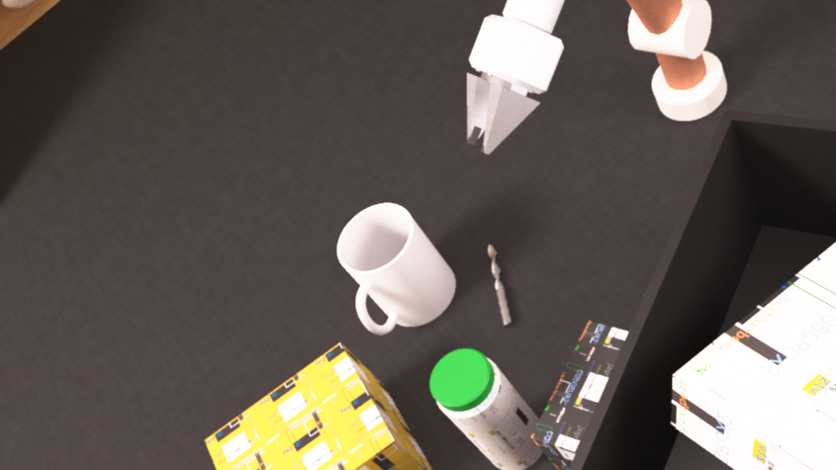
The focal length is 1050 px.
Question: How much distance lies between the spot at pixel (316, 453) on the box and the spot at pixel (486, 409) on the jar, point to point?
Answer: 19.3 centimeters

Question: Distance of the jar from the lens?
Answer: 93 centimeters

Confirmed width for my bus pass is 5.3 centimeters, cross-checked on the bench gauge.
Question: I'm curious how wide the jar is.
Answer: 6 centimeters

